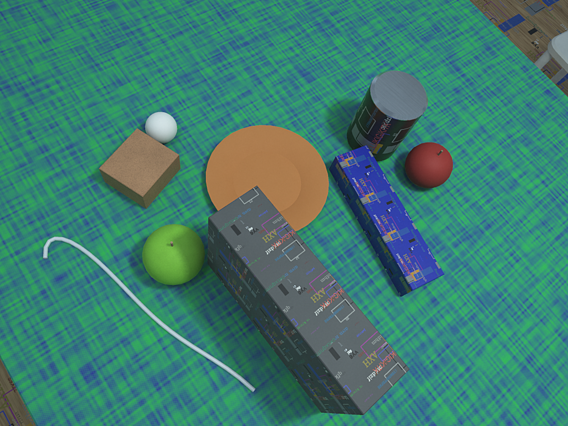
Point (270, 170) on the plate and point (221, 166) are 65 mm apart.
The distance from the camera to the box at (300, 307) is 394 mm.
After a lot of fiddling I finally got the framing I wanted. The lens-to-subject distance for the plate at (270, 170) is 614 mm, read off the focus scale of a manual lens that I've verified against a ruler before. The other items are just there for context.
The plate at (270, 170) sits 614 mm from the camera.
